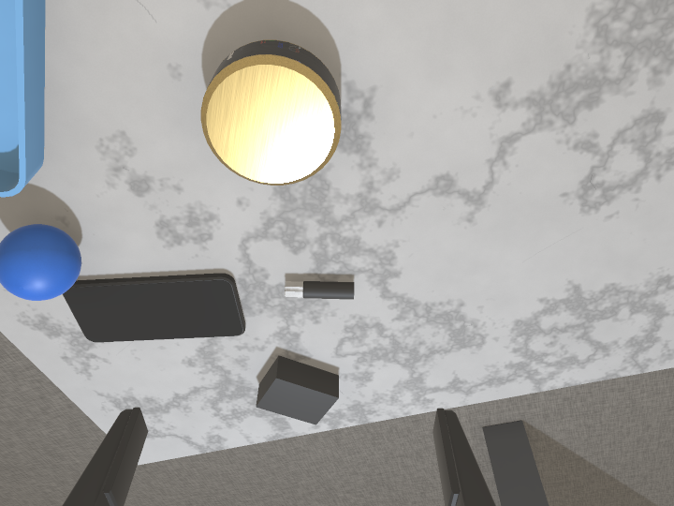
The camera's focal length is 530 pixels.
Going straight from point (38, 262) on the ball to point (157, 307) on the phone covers 10.7 cm.
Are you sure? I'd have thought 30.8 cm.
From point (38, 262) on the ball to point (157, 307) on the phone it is 10.7 cm.
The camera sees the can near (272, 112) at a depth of 31.5 cm.
